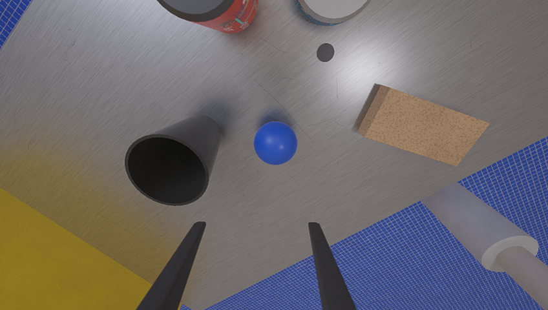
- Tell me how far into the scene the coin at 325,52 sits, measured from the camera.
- Its depth is about 259 mm.
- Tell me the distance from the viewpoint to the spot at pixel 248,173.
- Around 336 mm.
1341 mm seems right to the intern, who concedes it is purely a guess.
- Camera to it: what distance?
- Roughly 336 mm from the viewpoint.
